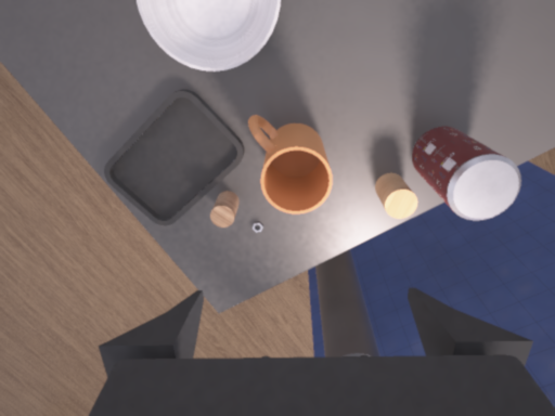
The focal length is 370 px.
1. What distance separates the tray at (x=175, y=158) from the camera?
Seen from the camera, the tray at (x=175, y=158) lies at a depth of 0.465 metres.
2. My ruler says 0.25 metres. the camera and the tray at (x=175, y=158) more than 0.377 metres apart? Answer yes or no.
no
